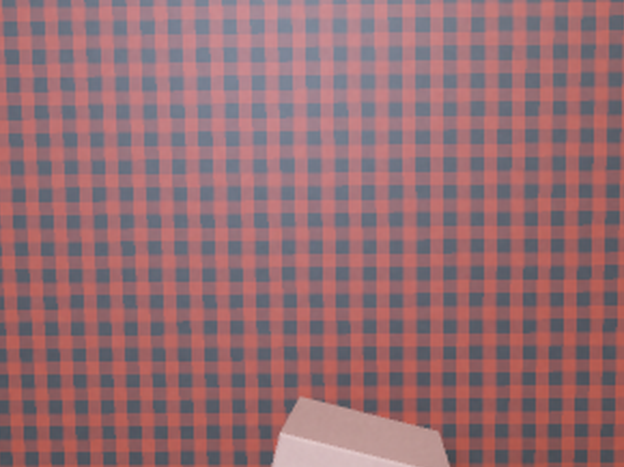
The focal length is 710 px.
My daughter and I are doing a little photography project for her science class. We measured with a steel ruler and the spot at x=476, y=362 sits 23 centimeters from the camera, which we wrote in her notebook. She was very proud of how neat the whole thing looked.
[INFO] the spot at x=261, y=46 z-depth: 23.9 centimeters
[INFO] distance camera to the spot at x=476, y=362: 23 centimeters
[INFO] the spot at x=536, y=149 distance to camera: 23 centimeters
